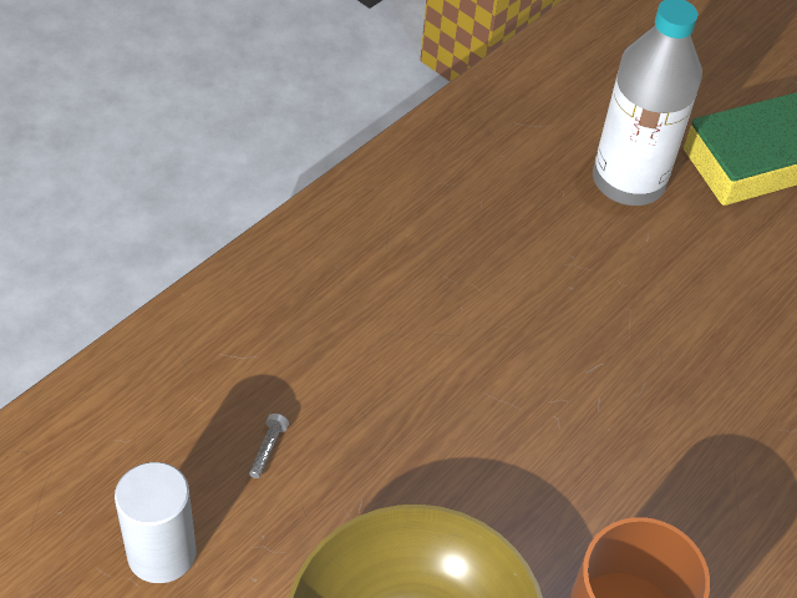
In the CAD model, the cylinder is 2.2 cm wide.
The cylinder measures 2.2 cm across.
